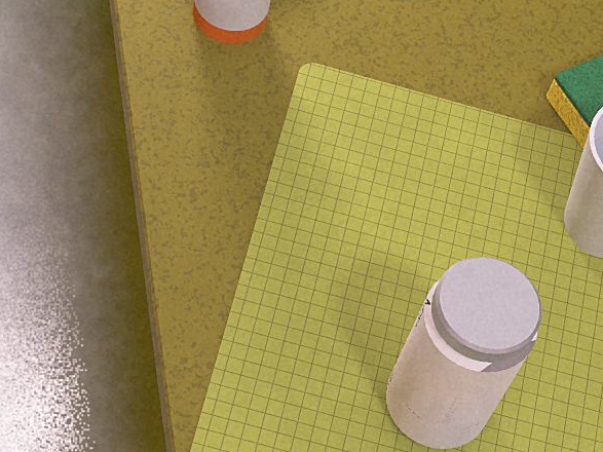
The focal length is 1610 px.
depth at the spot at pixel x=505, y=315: 903 millimeters
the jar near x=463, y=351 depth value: 897 millimeters
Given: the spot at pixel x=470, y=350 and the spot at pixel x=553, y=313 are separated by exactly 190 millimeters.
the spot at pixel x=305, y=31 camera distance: 1156 millimeters
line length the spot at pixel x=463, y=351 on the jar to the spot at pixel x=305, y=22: 353 millimeters
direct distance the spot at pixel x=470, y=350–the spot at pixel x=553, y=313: 190 millimeters
